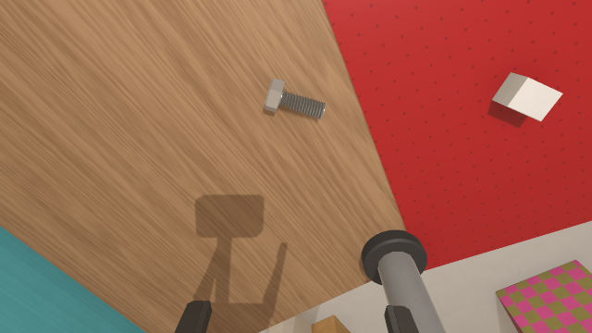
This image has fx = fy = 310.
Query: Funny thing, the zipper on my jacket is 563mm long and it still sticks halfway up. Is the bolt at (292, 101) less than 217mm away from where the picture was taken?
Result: Nope.
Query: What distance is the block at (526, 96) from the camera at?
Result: I'd say 317mm.
